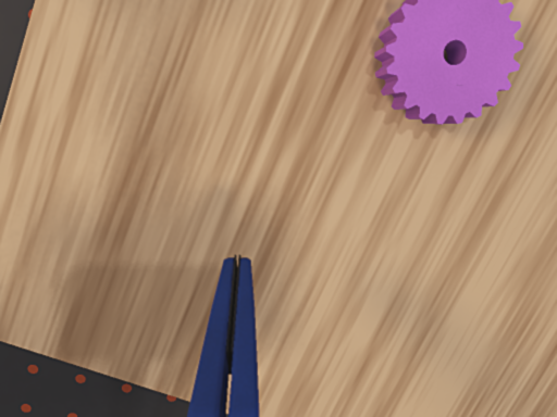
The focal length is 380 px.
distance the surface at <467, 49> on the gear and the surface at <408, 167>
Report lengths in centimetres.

5 centimeters

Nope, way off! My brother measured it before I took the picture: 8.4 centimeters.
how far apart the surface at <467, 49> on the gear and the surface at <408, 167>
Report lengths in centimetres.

8.4 centimeters

